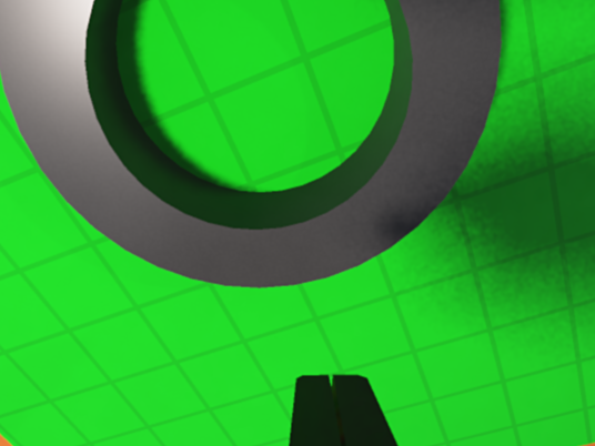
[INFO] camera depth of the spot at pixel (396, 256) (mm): 169
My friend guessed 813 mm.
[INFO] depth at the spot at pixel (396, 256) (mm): 169
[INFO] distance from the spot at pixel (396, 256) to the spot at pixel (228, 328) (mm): 68
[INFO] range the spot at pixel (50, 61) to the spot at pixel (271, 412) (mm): 156
